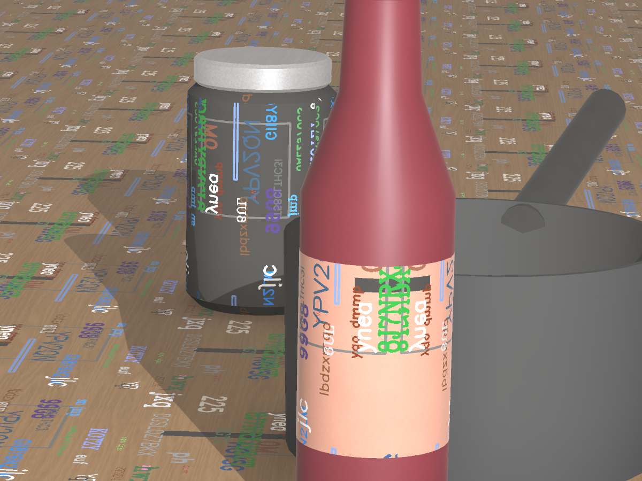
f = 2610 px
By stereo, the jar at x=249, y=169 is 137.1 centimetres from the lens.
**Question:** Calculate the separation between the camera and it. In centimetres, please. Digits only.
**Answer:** 137.1

